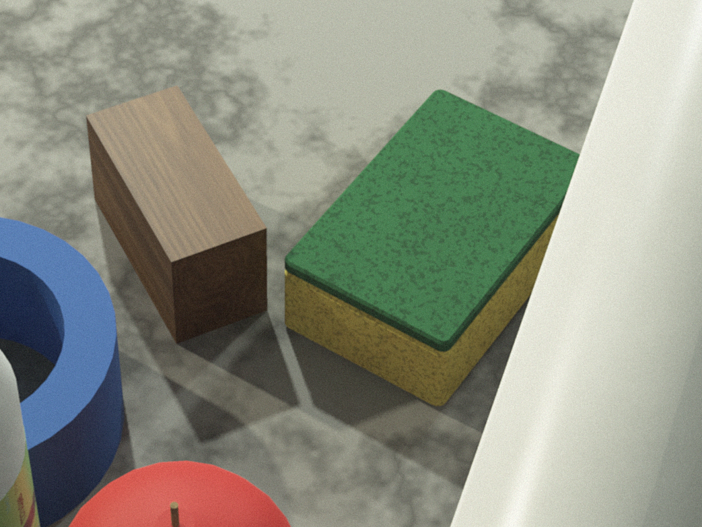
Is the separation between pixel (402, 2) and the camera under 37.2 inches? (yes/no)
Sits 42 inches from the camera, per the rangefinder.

No.

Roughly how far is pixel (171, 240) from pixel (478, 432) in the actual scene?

6.1 inches.

